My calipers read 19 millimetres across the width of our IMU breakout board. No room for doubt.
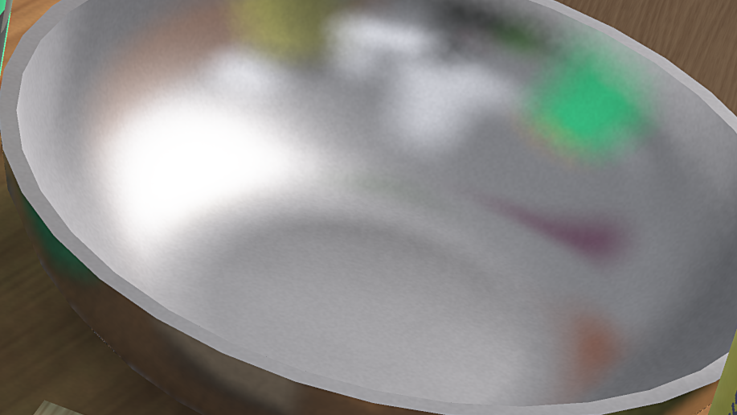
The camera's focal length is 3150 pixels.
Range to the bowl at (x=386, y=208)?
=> approximately 543 millimetres
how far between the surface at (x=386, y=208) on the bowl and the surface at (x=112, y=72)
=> approximately 54 millimetres
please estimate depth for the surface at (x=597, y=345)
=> approximately 519 millimetres
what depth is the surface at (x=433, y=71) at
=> approximately 552 millimetres
